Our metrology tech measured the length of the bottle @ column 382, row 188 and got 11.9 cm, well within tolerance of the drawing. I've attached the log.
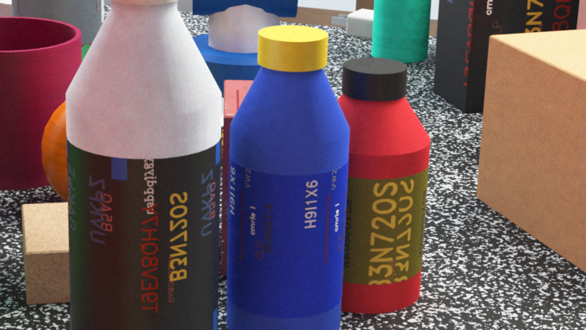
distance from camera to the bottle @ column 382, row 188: 61.6 cm
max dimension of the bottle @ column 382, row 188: 11.9 cm
